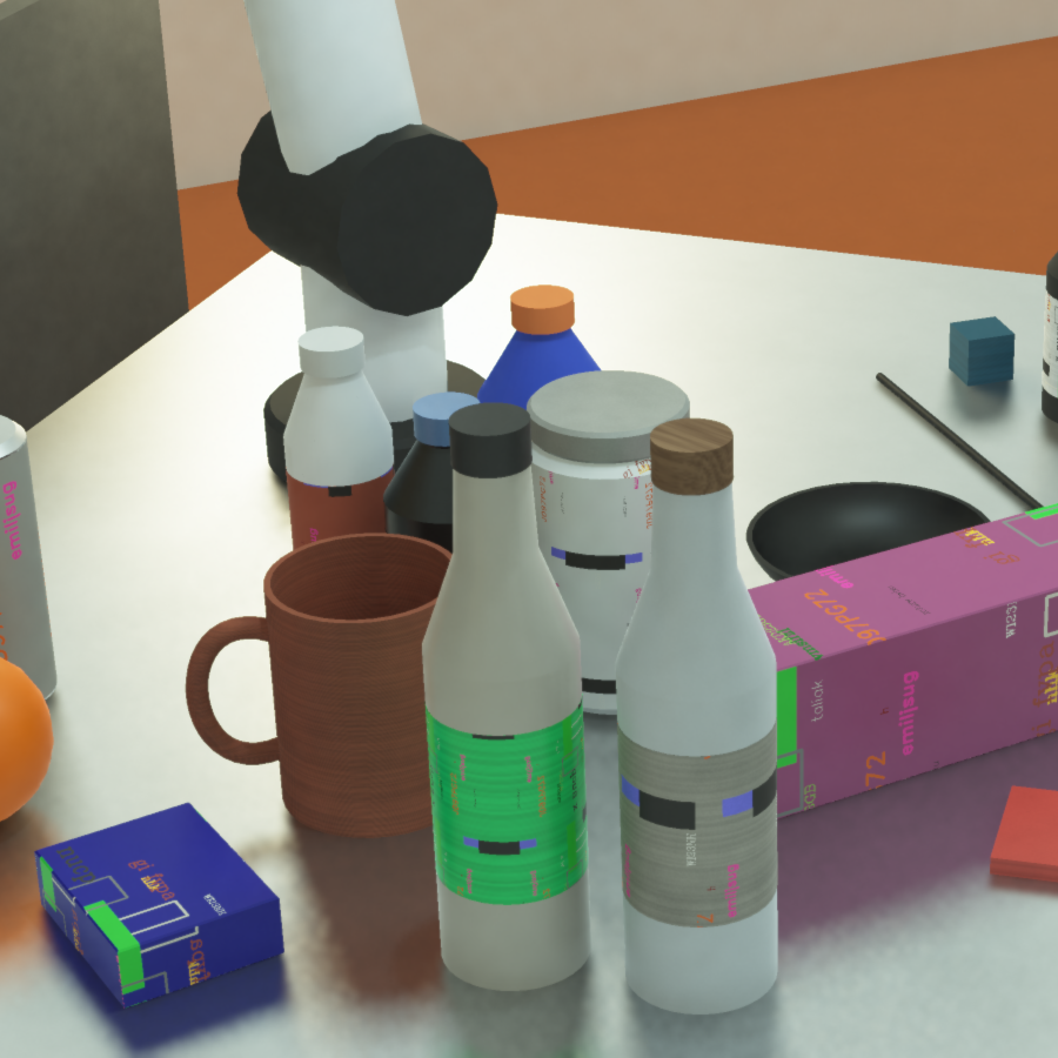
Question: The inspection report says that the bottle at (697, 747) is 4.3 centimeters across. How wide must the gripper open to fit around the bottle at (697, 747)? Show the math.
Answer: Actual size = 4.3 cm (as stated)
No estimate is needed, so the answer is 4.3 cm.
